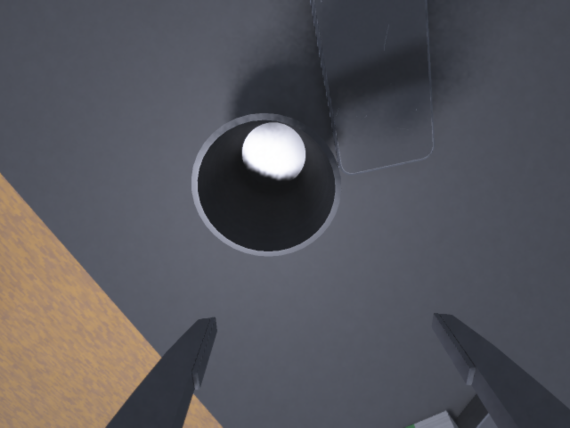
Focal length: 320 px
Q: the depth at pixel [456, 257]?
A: 27 cm.
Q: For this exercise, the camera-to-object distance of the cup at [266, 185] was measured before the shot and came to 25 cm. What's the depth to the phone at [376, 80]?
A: 21.7 cm.
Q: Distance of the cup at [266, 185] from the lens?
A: 25 cm.
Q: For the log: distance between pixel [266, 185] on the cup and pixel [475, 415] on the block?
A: 32.4 cm.
